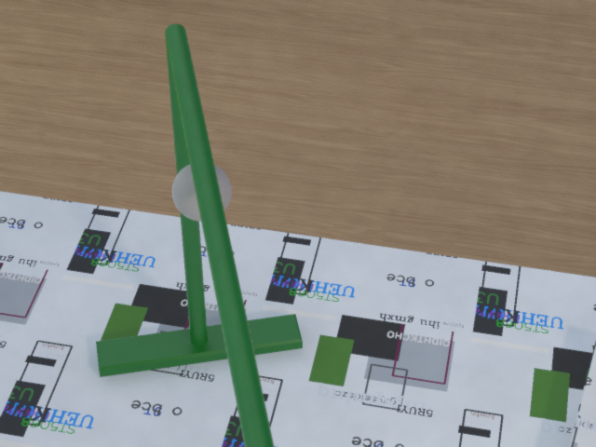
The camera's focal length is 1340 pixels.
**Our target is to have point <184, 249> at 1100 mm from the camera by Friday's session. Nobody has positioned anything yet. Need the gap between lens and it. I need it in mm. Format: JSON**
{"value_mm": 975}

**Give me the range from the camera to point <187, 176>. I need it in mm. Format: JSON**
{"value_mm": 764}

